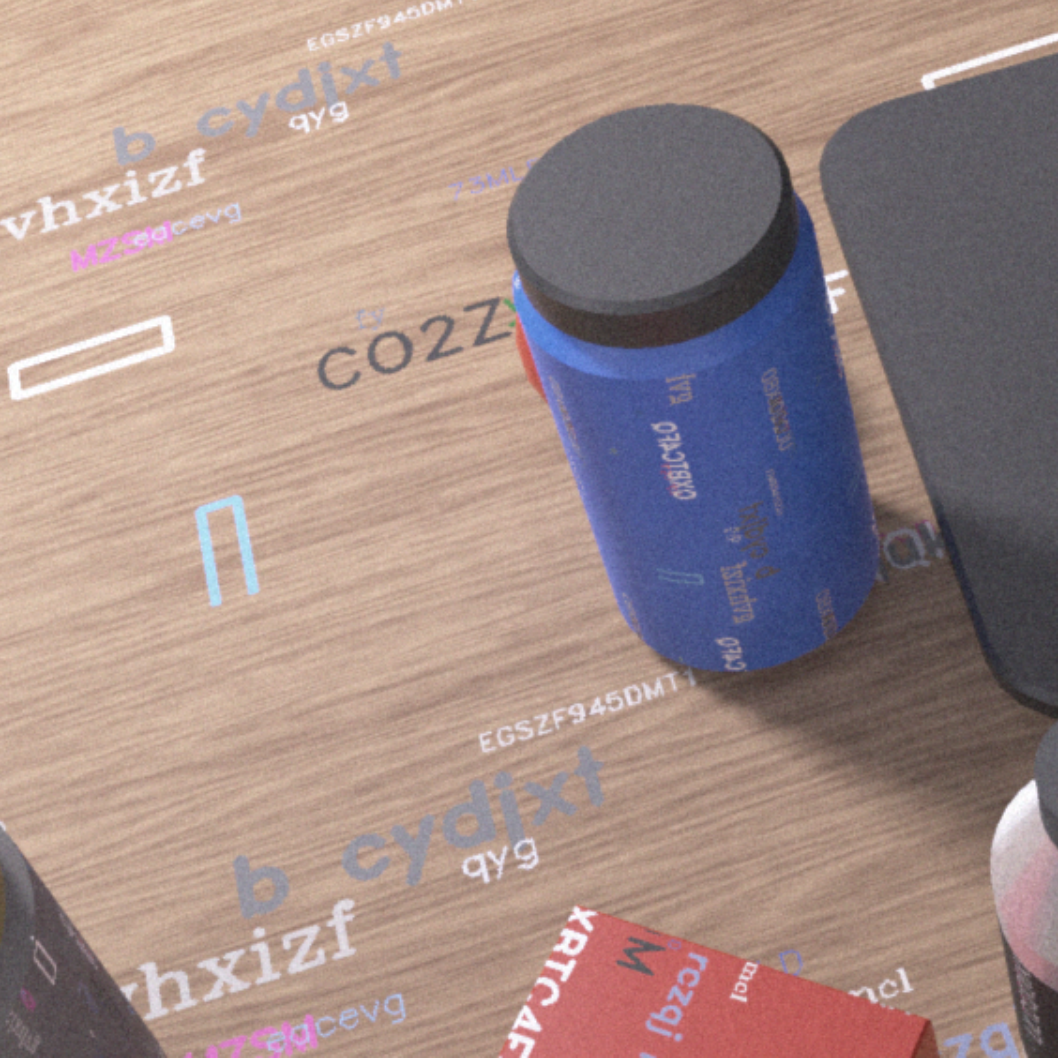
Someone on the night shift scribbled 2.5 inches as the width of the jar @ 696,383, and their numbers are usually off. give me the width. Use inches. 2.6 inches
